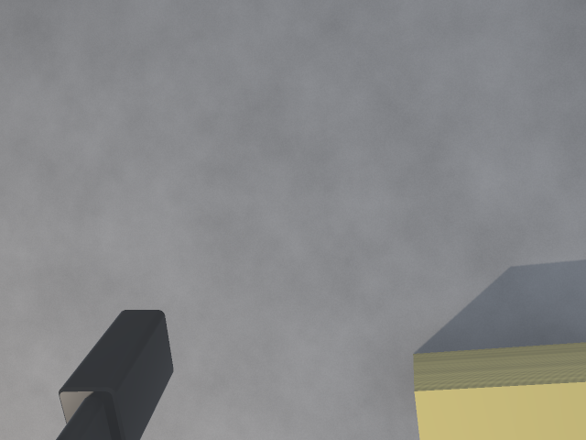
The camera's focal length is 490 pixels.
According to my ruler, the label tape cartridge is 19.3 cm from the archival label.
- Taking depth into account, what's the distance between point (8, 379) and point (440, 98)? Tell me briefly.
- Close to 33.4 cm.
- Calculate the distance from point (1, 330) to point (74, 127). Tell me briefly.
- Somewhere around 14.5 cm.
